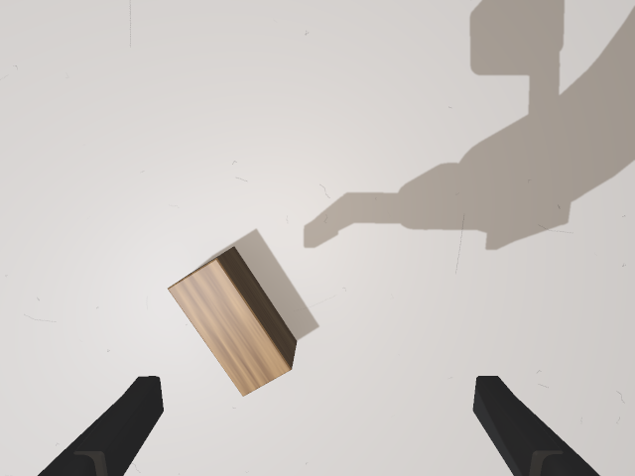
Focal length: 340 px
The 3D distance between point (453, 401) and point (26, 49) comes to 350 mm.
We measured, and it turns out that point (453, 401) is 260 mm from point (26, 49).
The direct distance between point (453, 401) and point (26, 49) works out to 260 mm.
